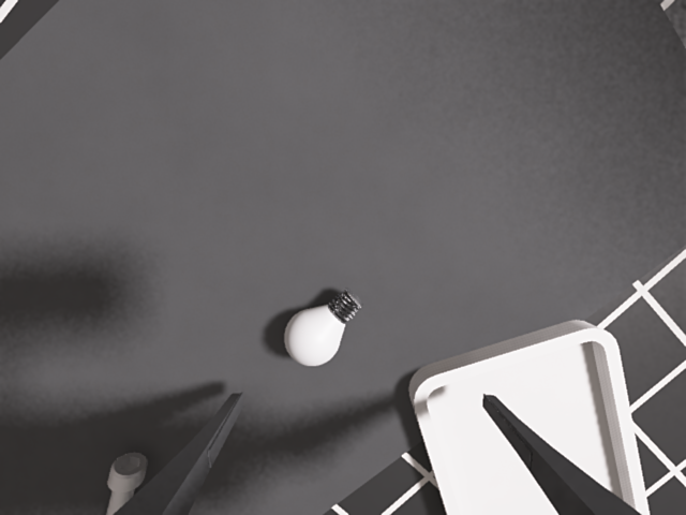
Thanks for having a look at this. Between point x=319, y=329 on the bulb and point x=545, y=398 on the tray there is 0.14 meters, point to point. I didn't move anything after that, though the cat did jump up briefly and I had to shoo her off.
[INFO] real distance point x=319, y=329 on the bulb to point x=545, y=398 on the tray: 0.14 meters
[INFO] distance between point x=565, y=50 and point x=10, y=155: 0.281 meters
